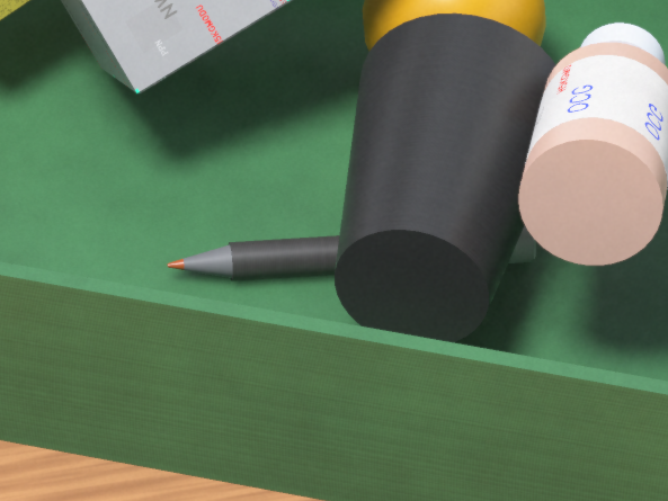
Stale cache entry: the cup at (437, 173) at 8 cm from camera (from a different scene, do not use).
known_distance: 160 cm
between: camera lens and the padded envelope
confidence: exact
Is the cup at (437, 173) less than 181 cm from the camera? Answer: yep
